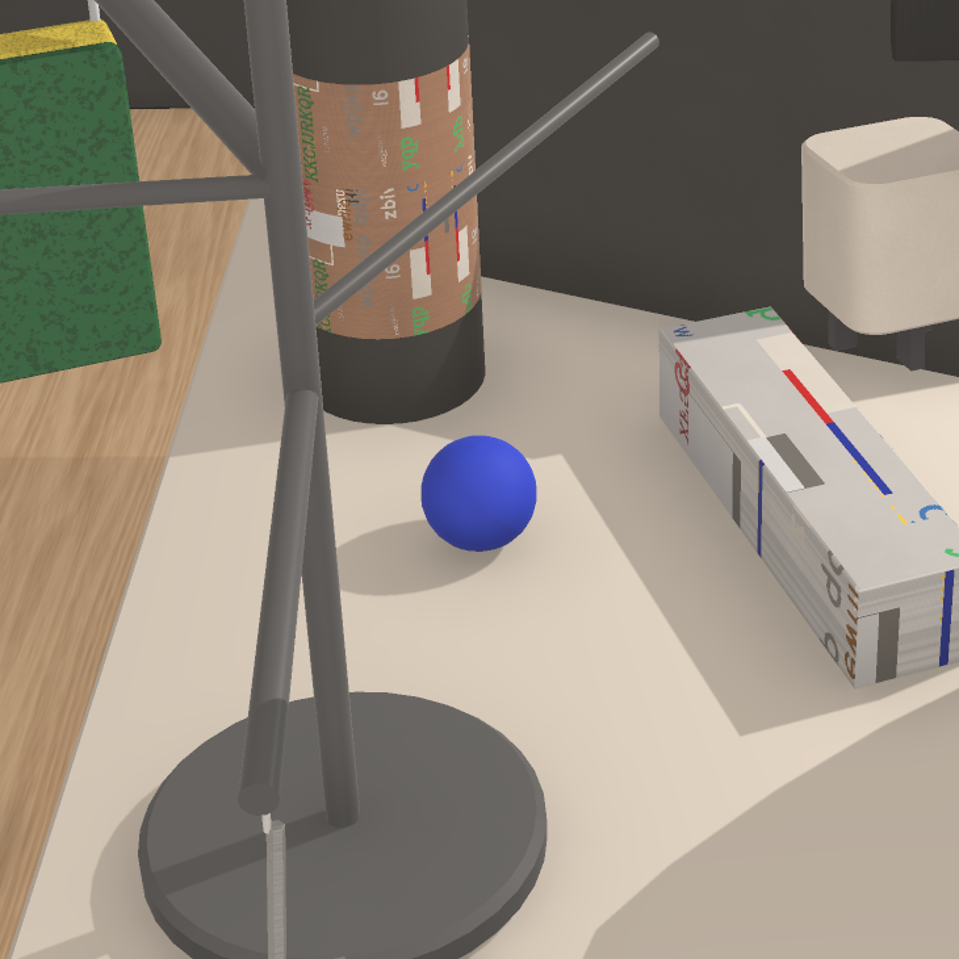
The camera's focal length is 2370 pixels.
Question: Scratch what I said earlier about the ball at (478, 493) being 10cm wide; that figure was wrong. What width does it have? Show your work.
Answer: Distance ~ 86.4 cm
Edge pixels: (421, 493), (536, 493)
Apparent span = 536 - 421 = 115 px
Real span = distance * apparent span / focal length = 86.4 * 115 / 2370 = 4.2 cm
